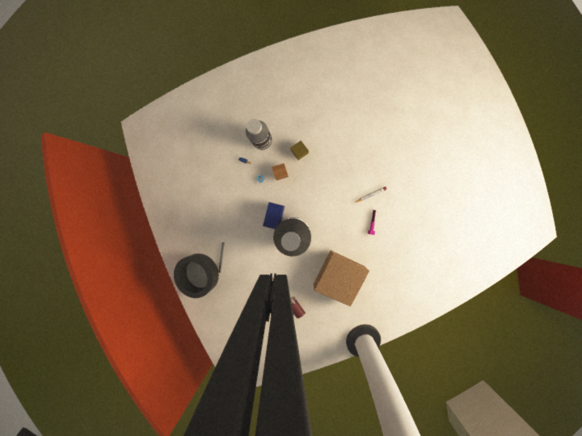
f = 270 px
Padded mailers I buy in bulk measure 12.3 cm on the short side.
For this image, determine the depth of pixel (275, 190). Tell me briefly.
Roughly 63.4 cm.
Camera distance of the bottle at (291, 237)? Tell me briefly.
It's about 42.3 cm away.
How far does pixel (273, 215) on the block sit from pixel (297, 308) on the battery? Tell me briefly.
Estimated: 22.9 cm.
